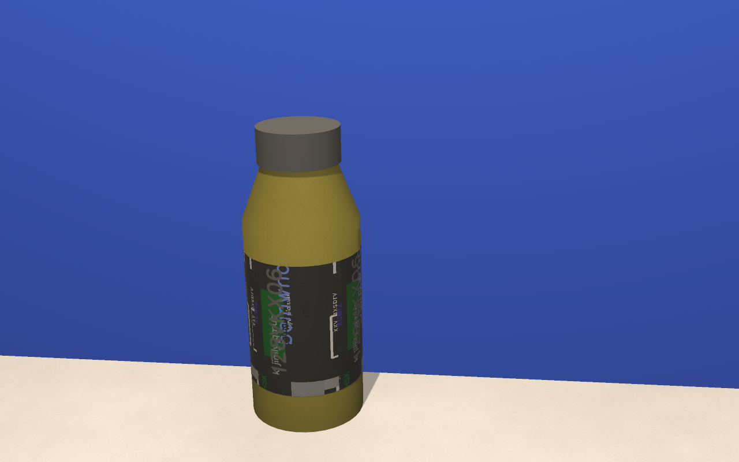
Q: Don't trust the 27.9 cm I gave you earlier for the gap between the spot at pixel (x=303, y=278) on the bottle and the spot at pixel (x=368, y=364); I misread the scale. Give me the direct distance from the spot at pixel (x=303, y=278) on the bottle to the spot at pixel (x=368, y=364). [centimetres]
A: 36.7 cm
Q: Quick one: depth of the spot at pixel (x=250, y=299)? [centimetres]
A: 30.8 cm
